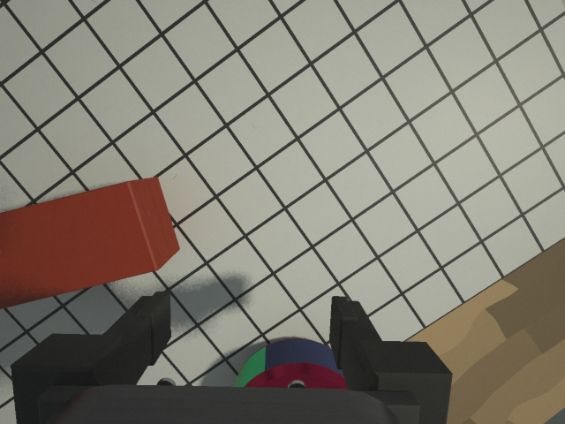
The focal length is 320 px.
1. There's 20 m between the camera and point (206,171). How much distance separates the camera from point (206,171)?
It looks closer to 20 cm, so I'd double-check that 20 m.
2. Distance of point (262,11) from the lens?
around 18.7 cm
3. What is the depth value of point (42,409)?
around 8.2 cm
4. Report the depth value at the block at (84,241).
around 16.2 cm
